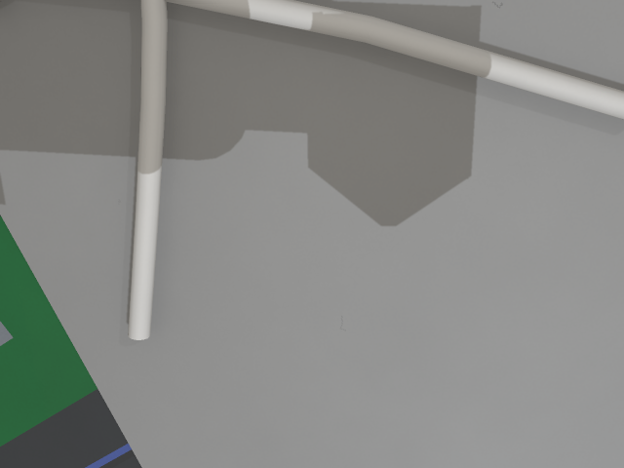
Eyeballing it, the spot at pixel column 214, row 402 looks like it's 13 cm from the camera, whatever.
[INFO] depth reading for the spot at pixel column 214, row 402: 17 cm
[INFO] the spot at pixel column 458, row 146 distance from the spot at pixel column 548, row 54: 3.3 cm
